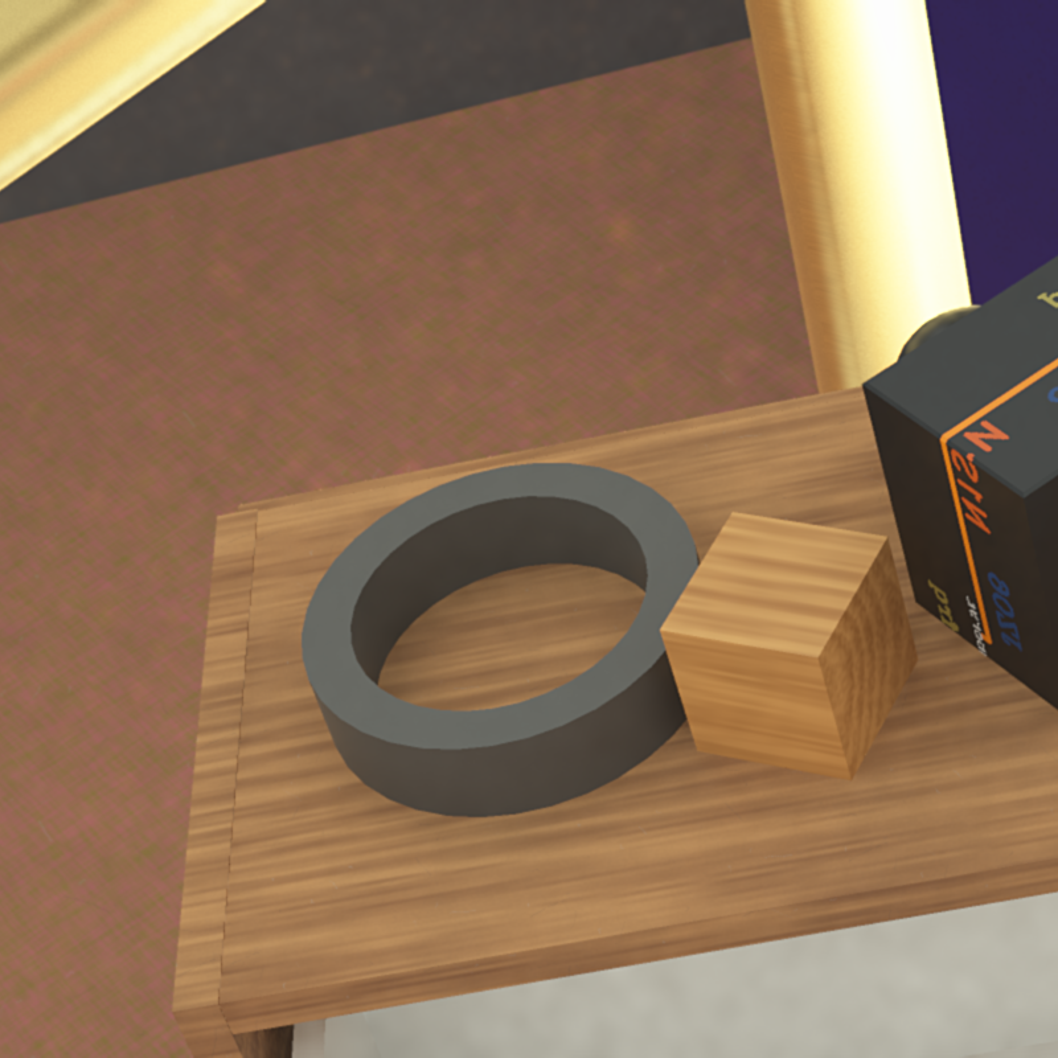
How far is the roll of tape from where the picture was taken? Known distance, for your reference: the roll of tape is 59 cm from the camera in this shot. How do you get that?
Depth: about 59.0 cm (given)
No estimate is needed, so the answer is 59.0 cm.
